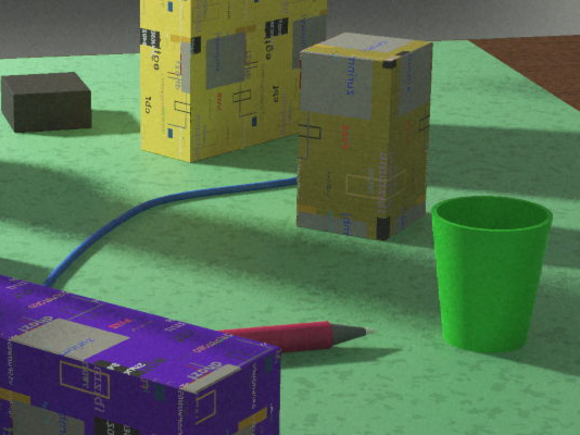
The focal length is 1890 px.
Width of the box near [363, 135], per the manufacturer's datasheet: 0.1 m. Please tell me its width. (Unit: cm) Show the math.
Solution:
Actual size ≈ 10.0 cm (your figure)
No estimate is needed, so the answer is 10.0 cm.
